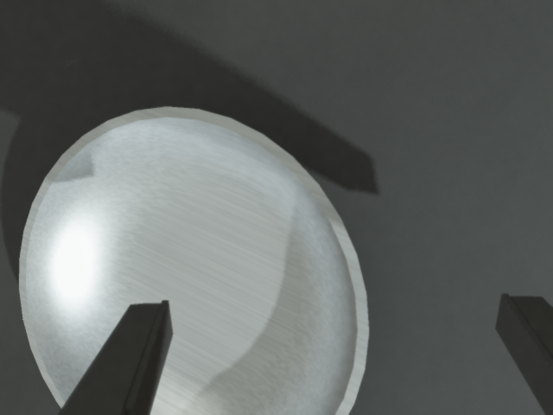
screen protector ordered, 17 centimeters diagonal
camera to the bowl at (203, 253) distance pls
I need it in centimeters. 18.1 centimeters
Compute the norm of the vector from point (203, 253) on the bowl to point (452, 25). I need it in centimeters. 10.5 centimeters
